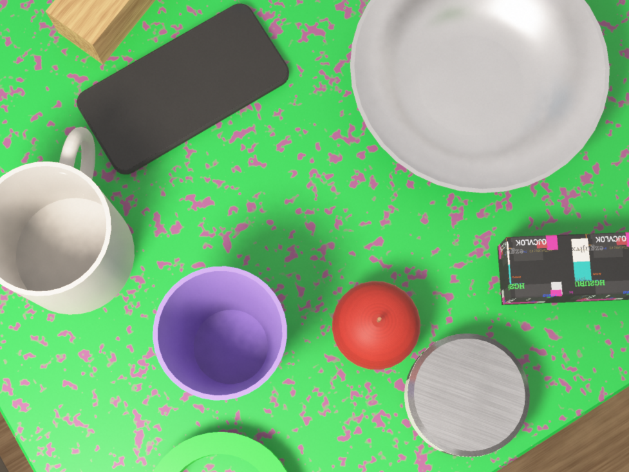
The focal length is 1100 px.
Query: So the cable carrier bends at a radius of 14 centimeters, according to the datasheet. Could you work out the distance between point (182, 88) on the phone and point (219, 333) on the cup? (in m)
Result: 0.187 m
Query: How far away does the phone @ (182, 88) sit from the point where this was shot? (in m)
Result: 0.828 m
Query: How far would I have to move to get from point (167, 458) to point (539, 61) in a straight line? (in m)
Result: 0.403 m
